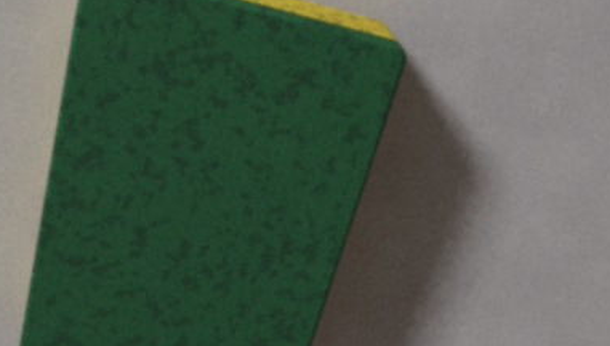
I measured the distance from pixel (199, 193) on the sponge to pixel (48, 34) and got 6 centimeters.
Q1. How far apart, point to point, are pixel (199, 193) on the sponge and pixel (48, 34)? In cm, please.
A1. 6cm

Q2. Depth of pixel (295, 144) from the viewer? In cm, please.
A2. Approx. 21.5cm

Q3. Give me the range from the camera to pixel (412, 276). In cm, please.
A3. Approx. 26.5cm

